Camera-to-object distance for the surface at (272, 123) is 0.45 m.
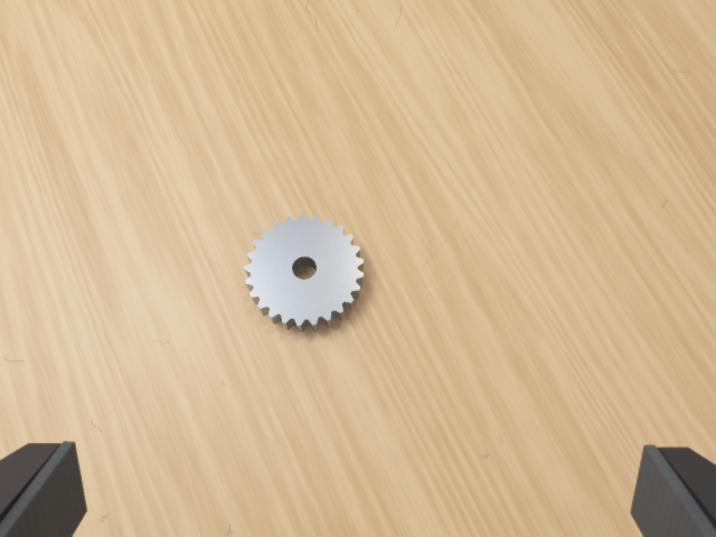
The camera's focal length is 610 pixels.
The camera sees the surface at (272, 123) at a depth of 0.45 m.
